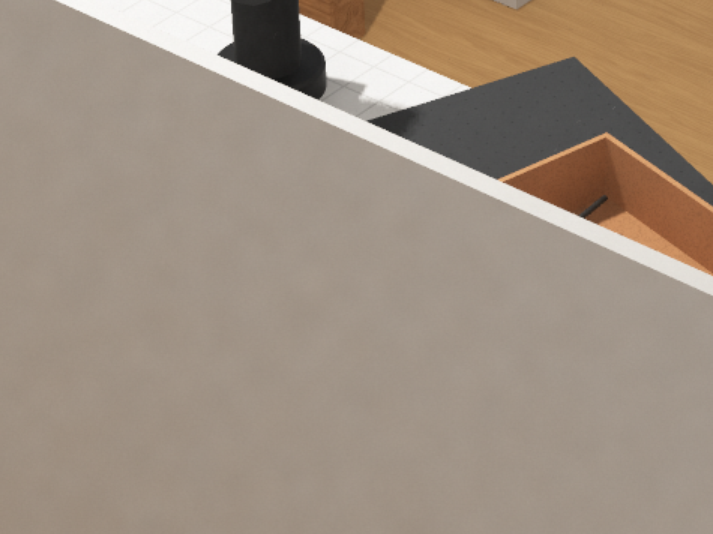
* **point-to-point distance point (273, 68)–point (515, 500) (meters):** 0.97
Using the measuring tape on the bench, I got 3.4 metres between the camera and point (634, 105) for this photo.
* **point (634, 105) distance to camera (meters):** 3.4
